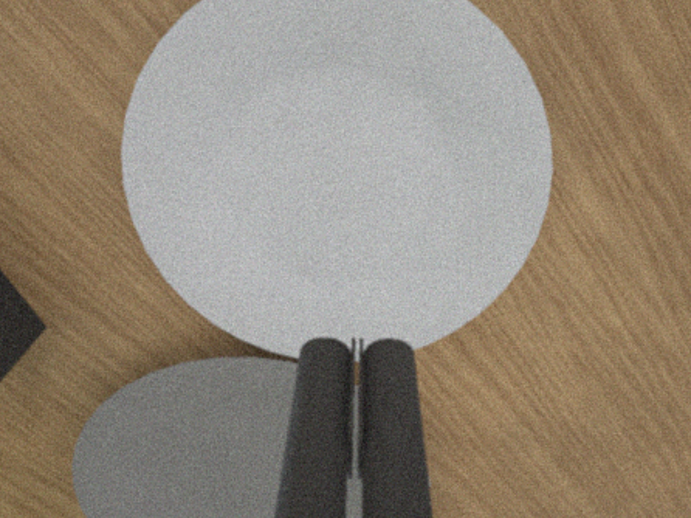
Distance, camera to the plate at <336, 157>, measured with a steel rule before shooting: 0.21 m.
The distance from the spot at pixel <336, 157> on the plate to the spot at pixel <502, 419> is 0.17 m.
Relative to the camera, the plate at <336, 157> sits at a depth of 0.21 m.
